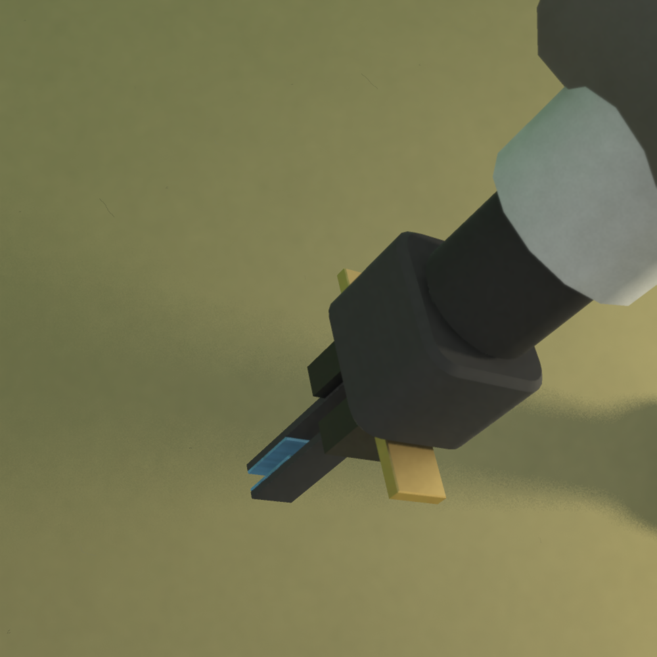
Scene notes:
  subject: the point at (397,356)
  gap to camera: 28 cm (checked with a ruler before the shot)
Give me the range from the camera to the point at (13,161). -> about 81.5 cm
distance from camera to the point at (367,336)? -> about 29.3 cm
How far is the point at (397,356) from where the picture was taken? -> 28 cm
